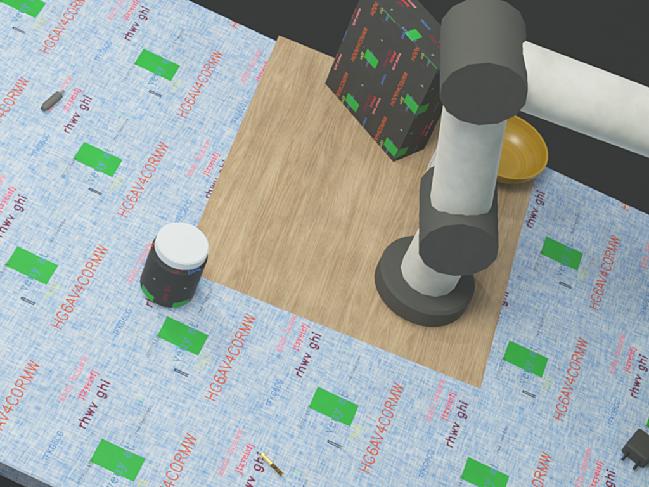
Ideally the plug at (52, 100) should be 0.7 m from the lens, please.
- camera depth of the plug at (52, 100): 2.6 m
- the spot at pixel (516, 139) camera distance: 2.8 m
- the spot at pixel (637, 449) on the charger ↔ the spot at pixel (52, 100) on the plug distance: 0.9 m
